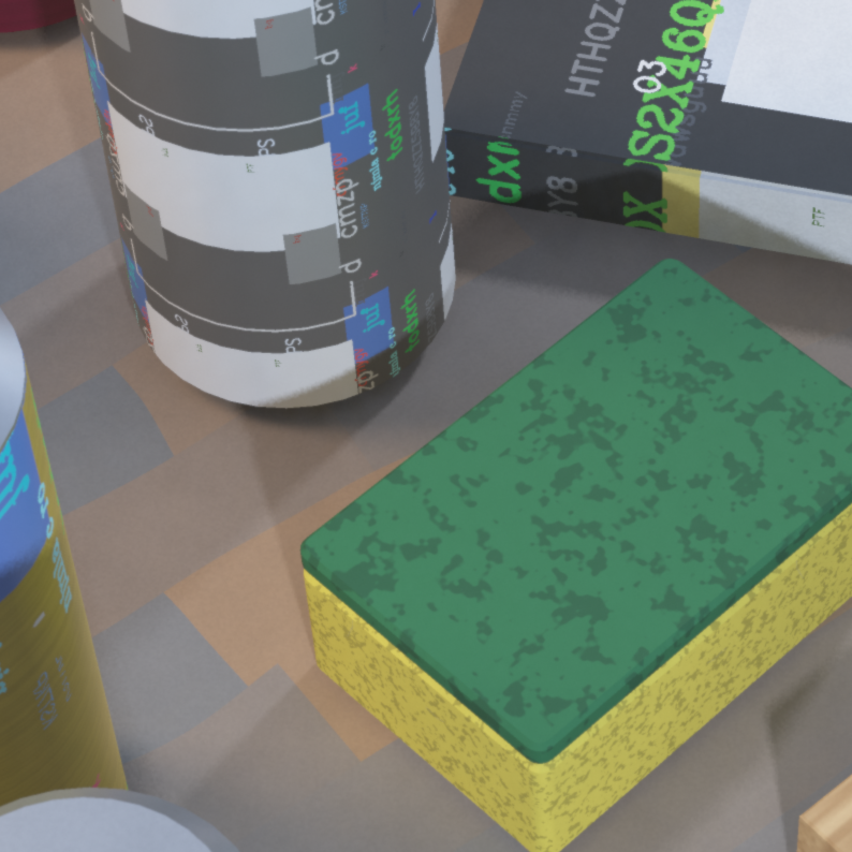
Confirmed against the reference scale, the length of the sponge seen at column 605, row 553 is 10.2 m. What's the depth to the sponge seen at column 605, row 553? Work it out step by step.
10.2 m can't be right, so I'll go by the picture.
Actual span ≈ 10.2 cm
Edges: (392, 730), (814, 361)
Apparent span = √((814 − 392)² + (730 − 361)²) = 561 px
Focal length ≈ 3320 px
Depth = focal length × actual span / apparent span = 3320 × 10.2 / 561 = 60.4 cm
